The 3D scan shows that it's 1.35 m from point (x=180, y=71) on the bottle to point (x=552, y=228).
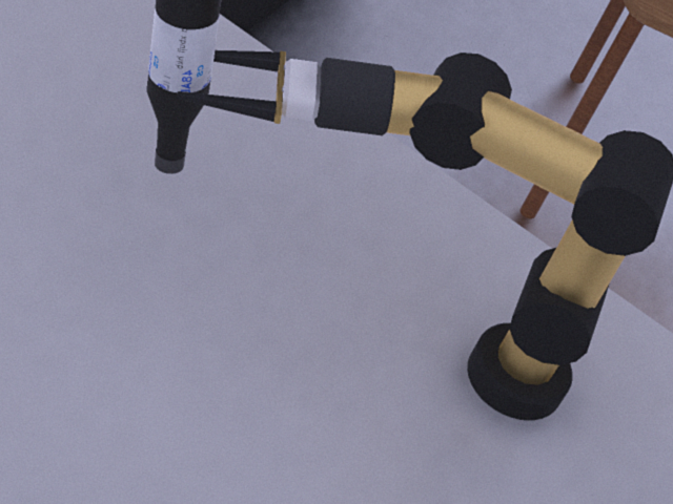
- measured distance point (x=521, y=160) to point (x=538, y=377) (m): 0.24
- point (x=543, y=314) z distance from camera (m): 1.78
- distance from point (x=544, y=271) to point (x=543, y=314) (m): 0.04
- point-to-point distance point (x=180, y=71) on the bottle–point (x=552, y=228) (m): 1.35
